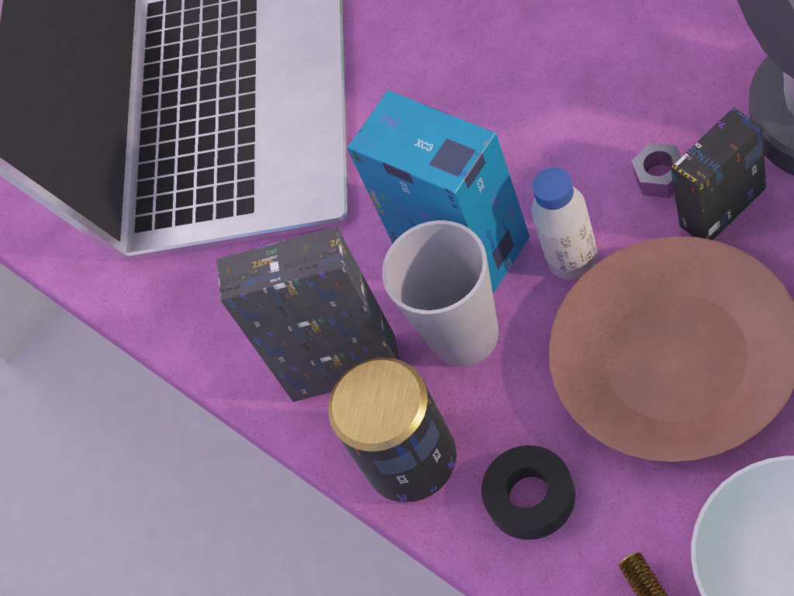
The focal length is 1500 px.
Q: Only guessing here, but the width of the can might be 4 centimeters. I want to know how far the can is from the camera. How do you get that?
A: Actual span ≈ 7.1 cm
Edge pixels: (352, 457), (434, 403)
Span in pixels = √((434 − 352)² + (457 − 403)²) = 98 px
Distance from the camera = focal length × actual span / span in pixels = 1500 × 7.1 / 98 = 108.7 cm
